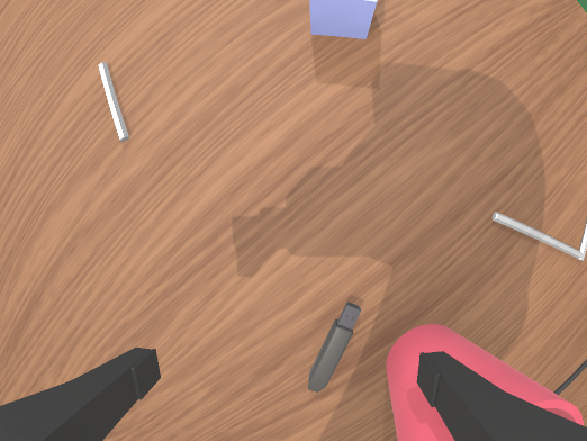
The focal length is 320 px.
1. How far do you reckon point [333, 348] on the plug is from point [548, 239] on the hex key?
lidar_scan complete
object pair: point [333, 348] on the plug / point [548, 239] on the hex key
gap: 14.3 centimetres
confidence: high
14.3 centimetres.
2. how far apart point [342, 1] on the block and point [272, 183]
Approximately 9.8 centimetres.
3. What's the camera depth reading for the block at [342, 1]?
Approximately 12.5 centimetres.
